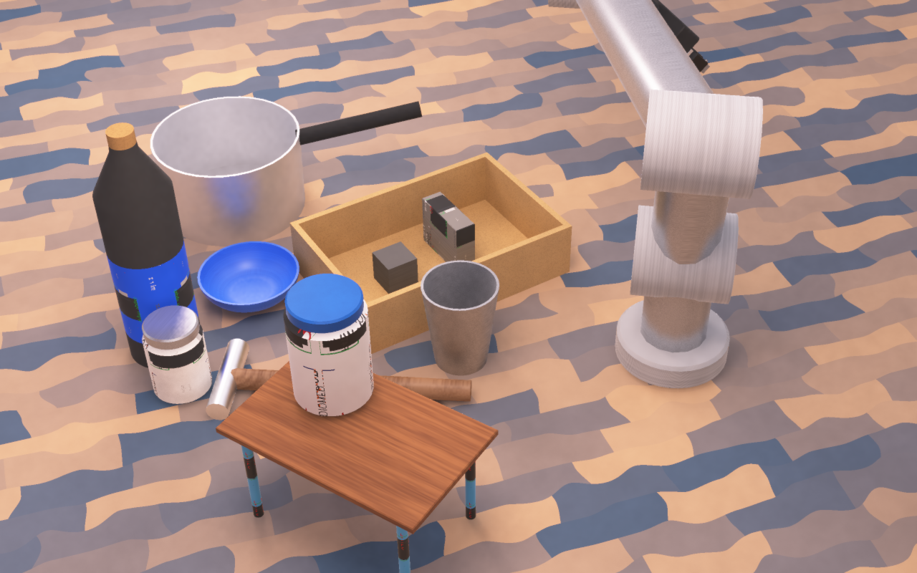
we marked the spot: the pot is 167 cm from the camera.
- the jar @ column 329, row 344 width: 7 cm
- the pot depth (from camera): 167 cm
